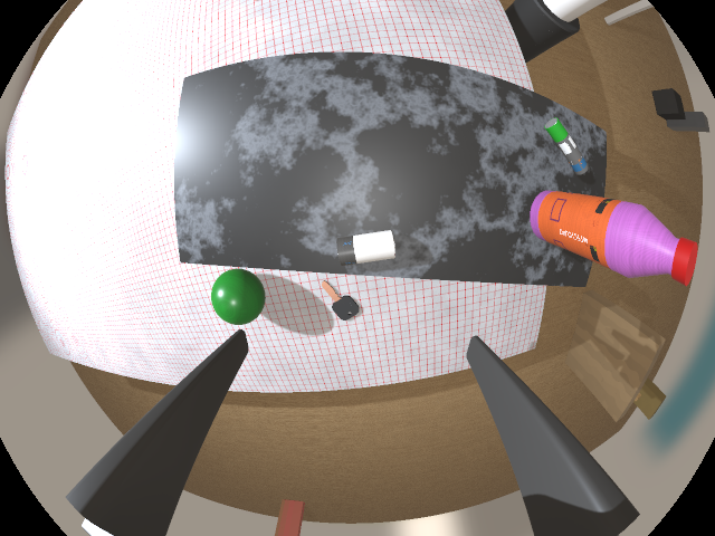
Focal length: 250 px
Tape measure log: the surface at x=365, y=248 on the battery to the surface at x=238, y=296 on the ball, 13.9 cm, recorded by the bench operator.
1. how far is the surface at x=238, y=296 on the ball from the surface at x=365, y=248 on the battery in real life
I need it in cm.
You said it's 13.9 cm.
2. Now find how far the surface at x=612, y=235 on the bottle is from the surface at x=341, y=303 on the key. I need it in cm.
Straight line: 29.5 cm.
